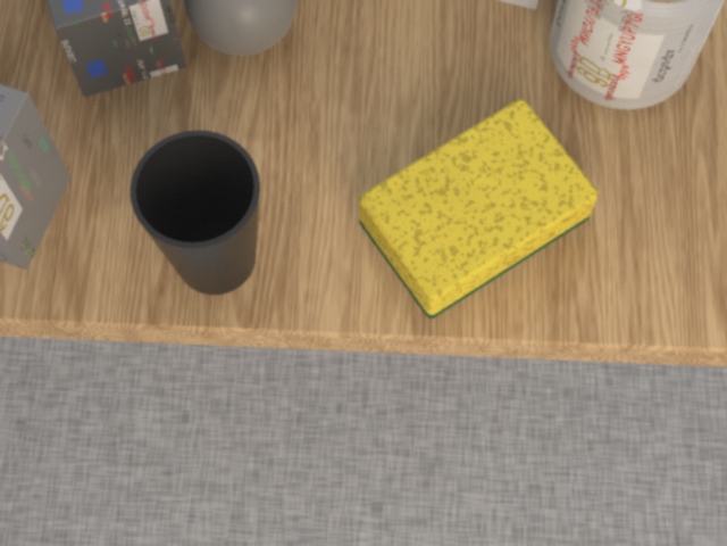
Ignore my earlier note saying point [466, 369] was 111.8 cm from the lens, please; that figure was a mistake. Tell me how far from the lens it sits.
139.5 cm
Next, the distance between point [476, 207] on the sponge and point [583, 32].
11.5 cm
